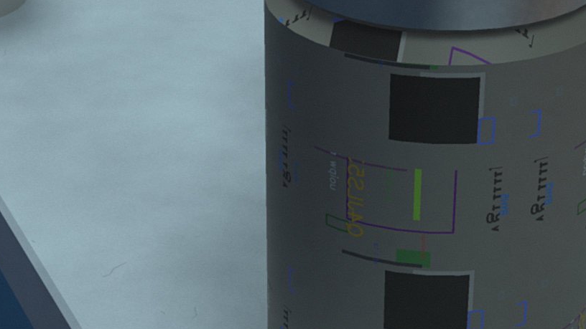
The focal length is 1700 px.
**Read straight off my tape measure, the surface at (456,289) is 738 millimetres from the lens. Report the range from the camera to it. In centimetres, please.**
Based on your figure, 73.8cm.

